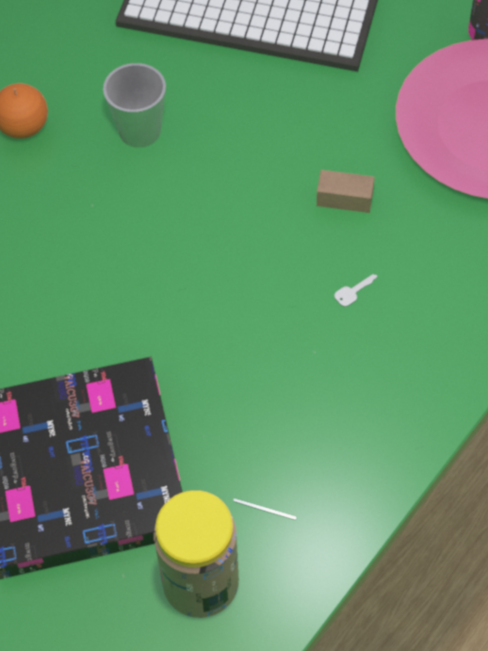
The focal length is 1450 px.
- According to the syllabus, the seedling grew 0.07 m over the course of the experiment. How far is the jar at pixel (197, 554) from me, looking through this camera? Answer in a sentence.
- Measured from the camera, the jar at pixel (197, 554) is 1.27 m away.
